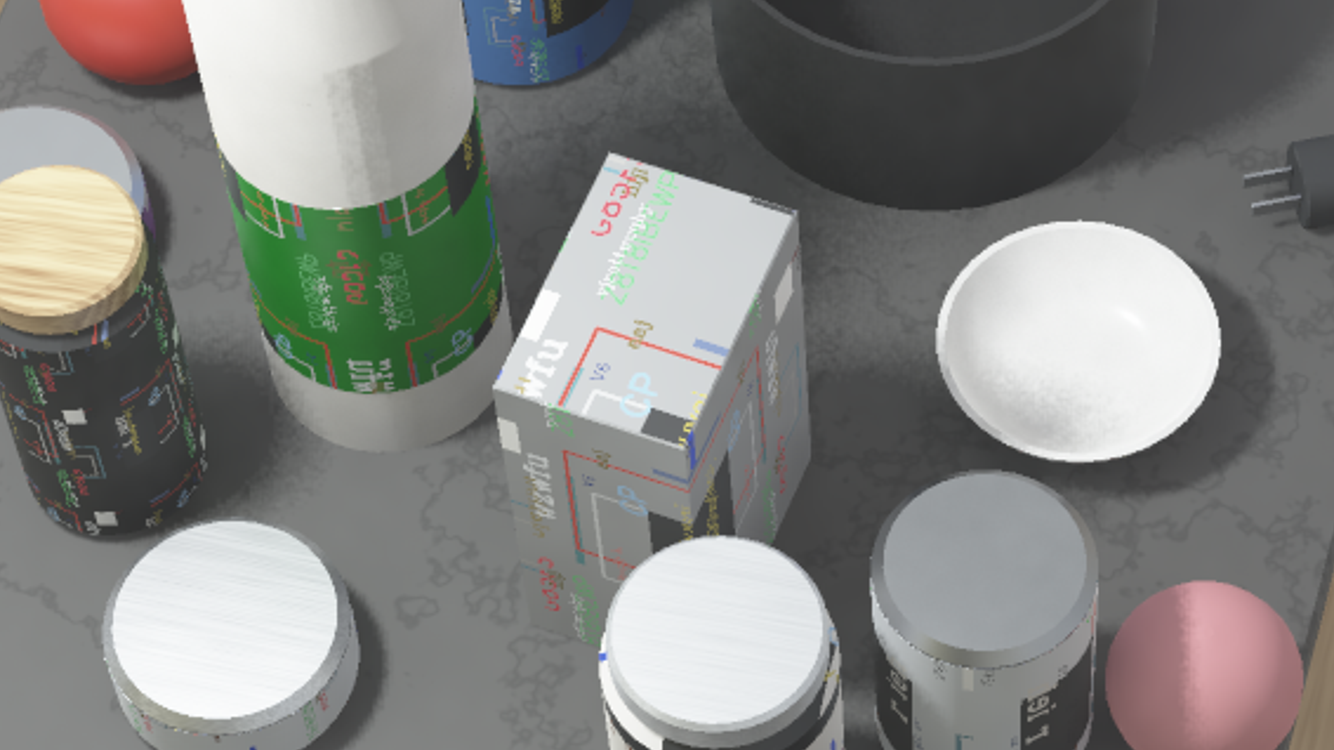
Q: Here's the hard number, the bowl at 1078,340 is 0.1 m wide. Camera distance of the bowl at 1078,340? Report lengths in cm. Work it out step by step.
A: Real size = 10.0 cm (from the question)
Edges: (936, 341), (1219, 341)
Apparent size = 1219 − 936 = 283 px
Focal length ≈ 4800 px
Distance from the camera = focal length × real size ÷ apparent size = 4800 × 10.0 ÷ 283 = 169.6 cm
